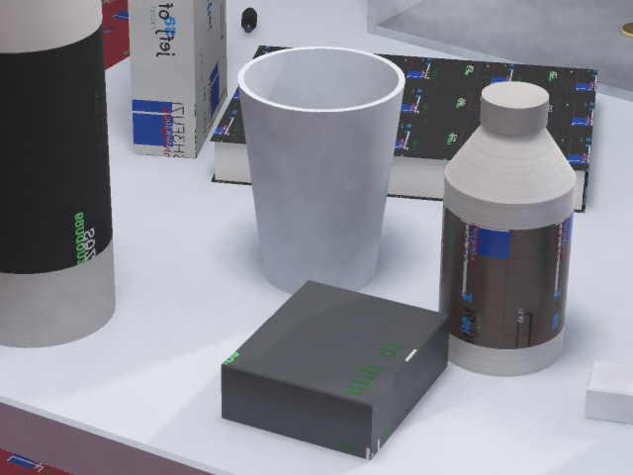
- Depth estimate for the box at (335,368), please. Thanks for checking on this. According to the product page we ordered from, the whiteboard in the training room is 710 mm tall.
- approx. 817 mm
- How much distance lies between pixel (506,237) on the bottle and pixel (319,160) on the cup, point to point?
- approx. 105 mm
